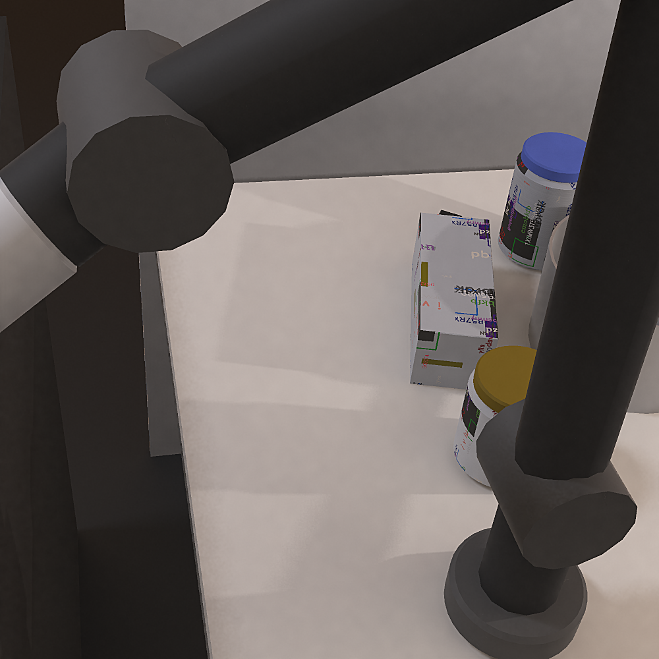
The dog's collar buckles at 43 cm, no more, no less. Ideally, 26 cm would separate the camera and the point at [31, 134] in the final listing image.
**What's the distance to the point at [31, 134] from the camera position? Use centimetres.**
The point at [31, 134] sits about 253.1 cm away.

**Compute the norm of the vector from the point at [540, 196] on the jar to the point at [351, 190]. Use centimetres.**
25.9 cm

